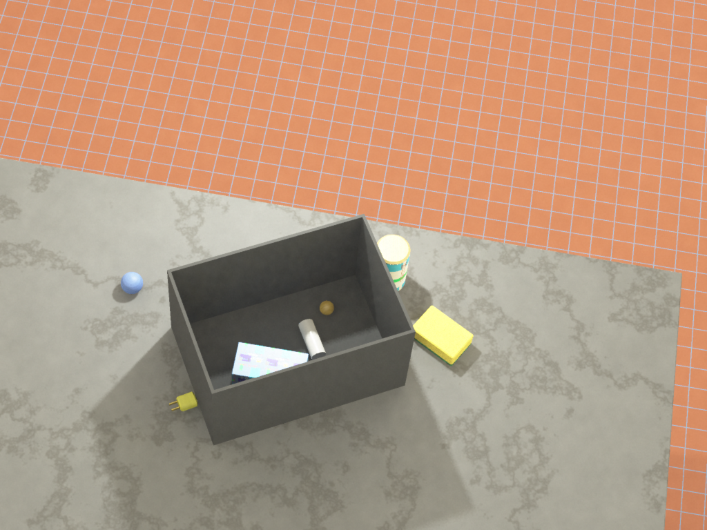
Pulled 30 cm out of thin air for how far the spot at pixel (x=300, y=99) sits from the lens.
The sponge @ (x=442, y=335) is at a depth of 316 cm.
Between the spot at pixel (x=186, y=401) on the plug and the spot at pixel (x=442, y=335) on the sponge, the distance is 50 cm.
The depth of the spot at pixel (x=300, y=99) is 438 cm.
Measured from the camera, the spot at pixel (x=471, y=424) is 311 cm away.
